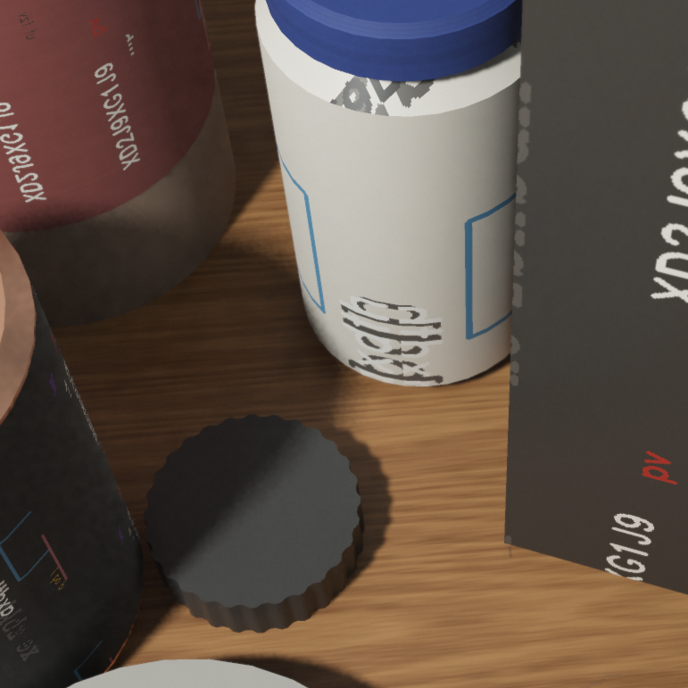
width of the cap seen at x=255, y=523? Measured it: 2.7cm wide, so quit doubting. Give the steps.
Actual size = 2.7 cm (your figure)
There's nothing to calculate: the width is 2.7 cm.
